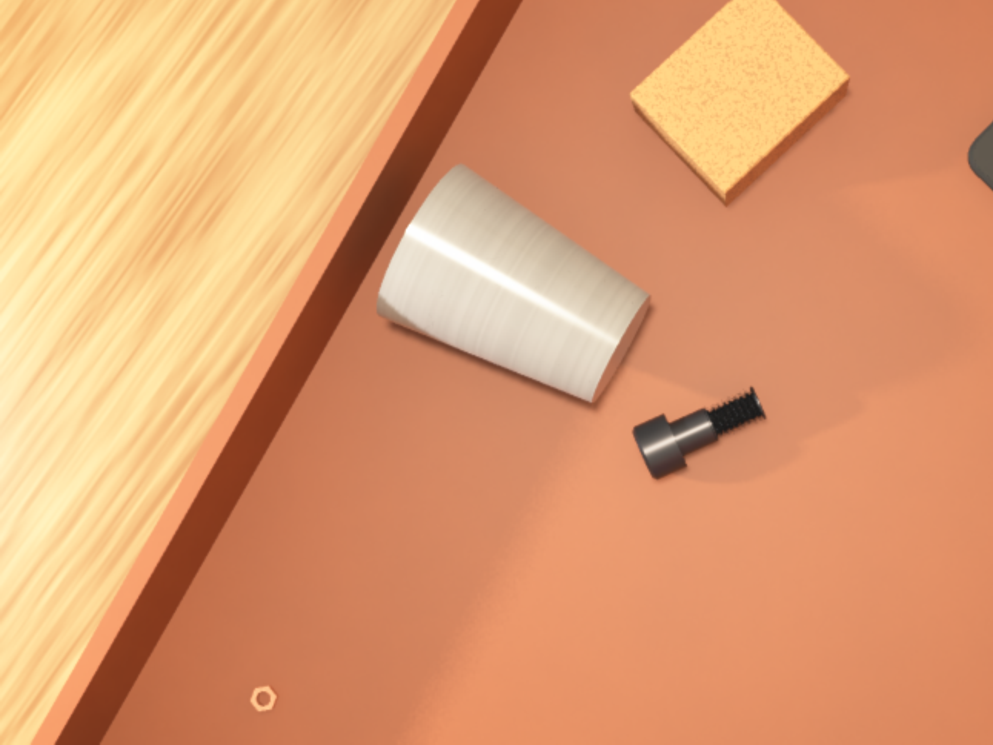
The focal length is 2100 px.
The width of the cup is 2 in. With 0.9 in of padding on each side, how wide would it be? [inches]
It works out to 3.8 in.
